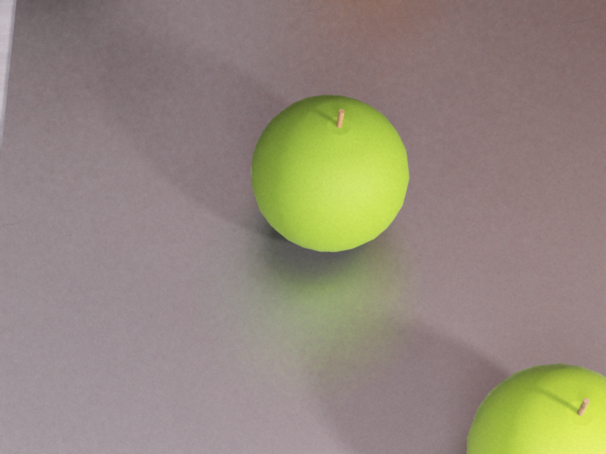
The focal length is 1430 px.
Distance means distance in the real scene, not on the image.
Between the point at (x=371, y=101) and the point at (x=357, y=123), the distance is 4.1 inches.
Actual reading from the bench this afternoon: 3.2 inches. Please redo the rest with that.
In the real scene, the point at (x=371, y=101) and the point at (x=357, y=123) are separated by 3.2 inches, point to point.
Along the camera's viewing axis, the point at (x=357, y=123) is 20.2 inches out.
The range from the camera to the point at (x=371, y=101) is 23.4 inches.
